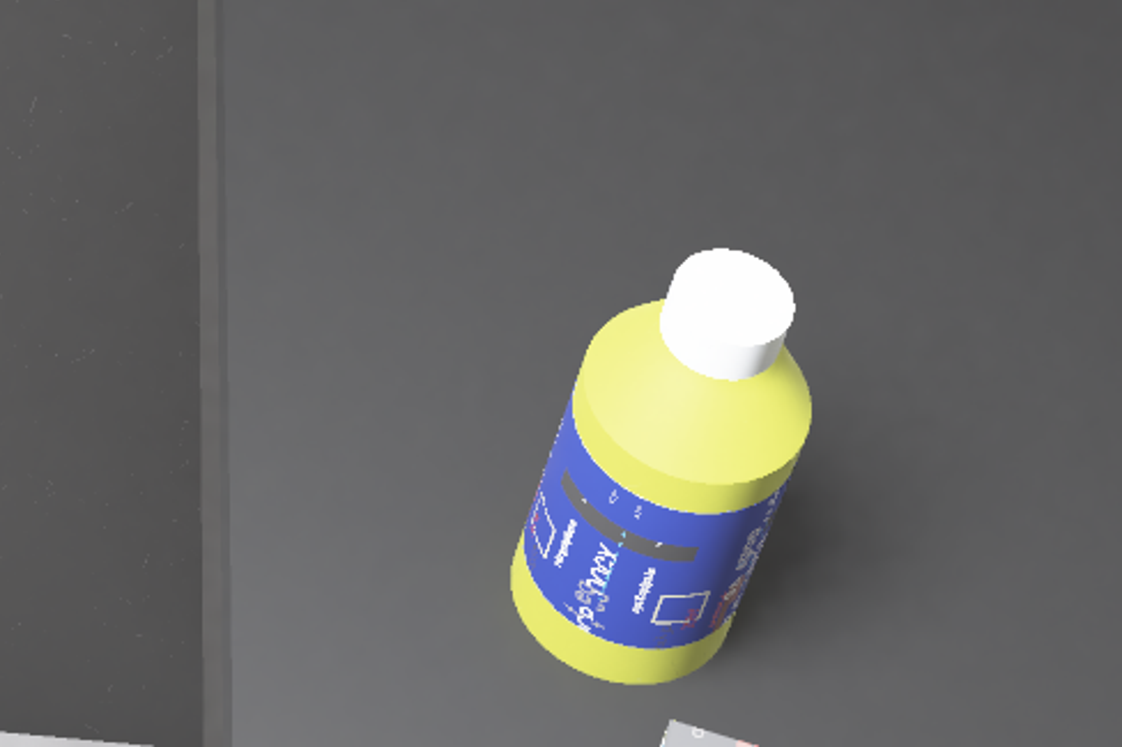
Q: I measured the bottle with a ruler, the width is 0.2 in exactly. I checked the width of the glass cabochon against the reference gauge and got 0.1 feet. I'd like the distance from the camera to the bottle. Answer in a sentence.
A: It's roughly 4.8 feet from the lens.
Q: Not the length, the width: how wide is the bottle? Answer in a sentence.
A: Roughly 0.2 feet. The 0.2 in figure must have the wrong number or unit.
